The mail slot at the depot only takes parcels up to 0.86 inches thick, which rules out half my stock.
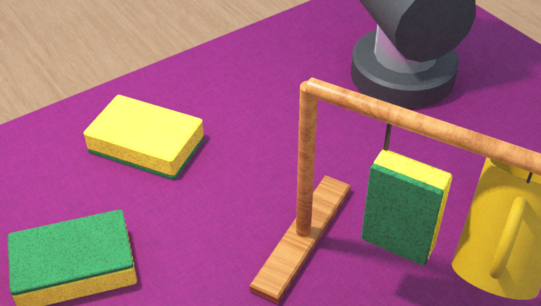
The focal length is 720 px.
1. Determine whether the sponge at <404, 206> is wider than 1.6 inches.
Yes.
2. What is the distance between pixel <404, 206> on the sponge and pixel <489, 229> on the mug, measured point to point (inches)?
2.6
